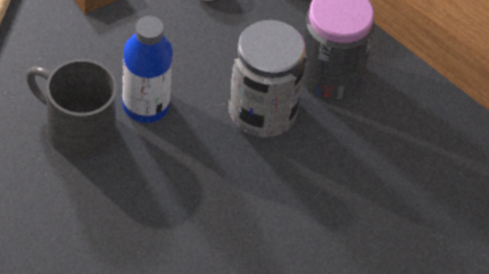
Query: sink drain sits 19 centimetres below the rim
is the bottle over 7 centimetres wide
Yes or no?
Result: No
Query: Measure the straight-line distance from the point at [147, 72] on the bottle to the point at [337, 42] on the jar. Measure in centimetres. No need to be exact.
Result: 22 centimetres
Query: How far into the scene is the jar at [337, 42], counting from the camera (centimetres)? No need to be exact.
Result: 196 centimetres
